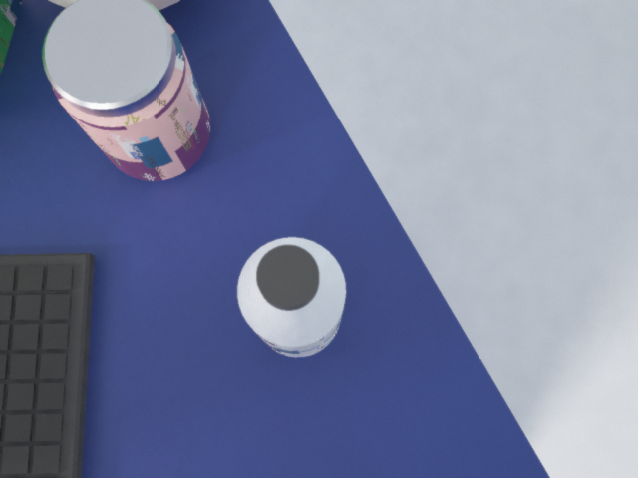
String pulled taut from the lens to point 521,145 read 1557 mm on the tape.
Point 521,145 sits 1557 mm from the camera.
